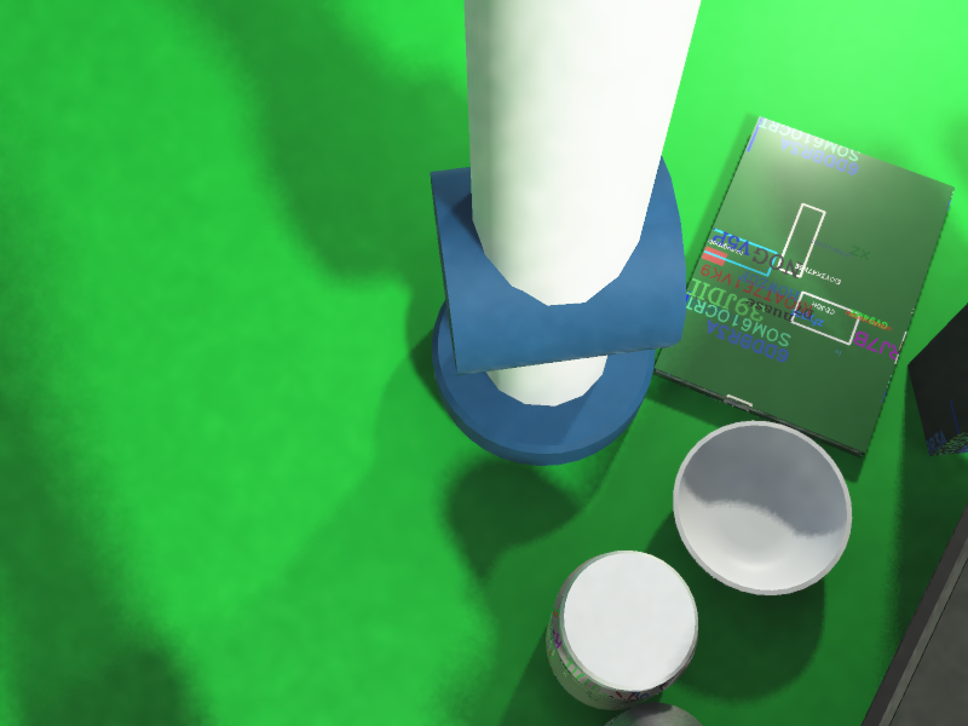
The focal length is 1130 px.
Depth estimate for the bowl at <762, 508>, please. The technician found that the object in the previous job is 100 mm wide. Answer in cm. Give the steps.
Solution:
Physical size ≈ 10.6 cm
Edge pixels: (673, 508), (851, 508)
Apparent size = 851 − 673 = 178 px
Distance from the camera = focal length × physical size ÷ apparent size = 1130 × 10.6 ÷ 178 = 67.3 cm
